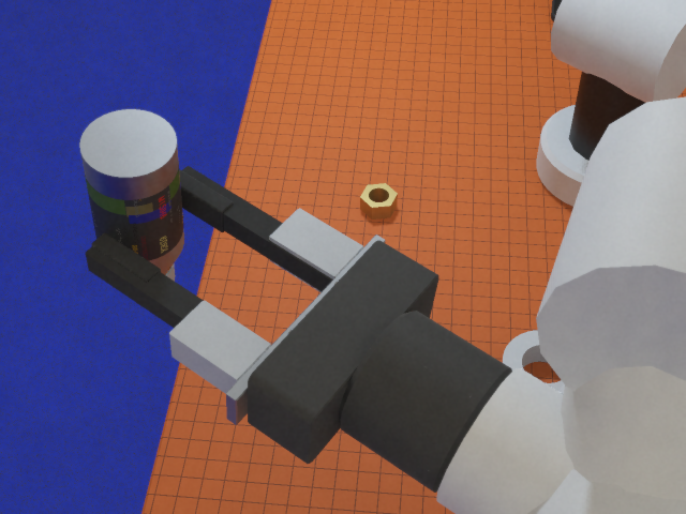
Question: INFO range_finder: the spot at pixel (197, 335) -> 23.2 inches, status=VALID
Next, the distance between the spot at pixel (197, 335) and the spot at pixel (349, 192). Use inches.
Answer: 20.2 inches

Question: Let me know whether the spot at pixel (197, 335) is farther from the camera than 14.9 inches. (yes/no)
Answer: yes

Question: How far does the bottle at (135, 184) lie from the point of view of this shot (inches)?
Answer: 23.4 inches

